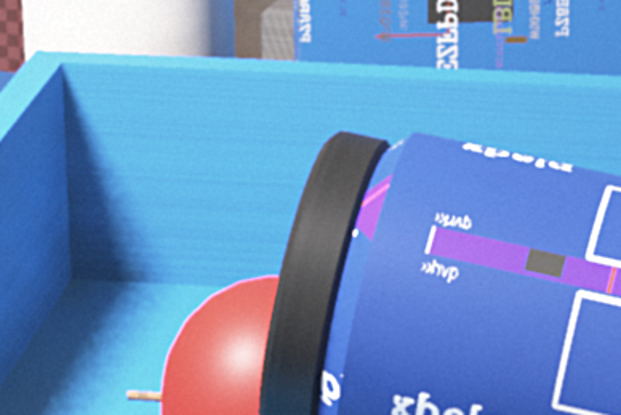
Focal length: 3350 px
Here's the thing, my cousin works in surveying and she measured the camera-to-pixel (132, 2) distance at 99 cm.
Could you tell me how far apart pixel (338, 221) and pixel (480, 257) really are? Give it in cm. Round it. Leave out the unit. 3
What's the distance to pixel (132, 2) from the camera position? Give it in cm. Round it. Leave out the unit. 99
